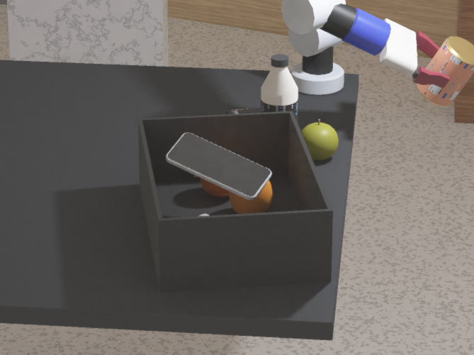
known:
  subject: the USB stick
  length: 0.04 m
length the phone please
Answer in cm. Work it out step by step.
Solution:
Depth ≈ 283.8 cm
Edges: (174, 145), (263, 186)
Size in pixels = √((263 − 174)² + (186 − 145)²) = 98 px
Focal length ≈ 1780 px
Actual size = depth × size in pixels / focal length = 283.8 × 98 / 1780 = 15.6 cm
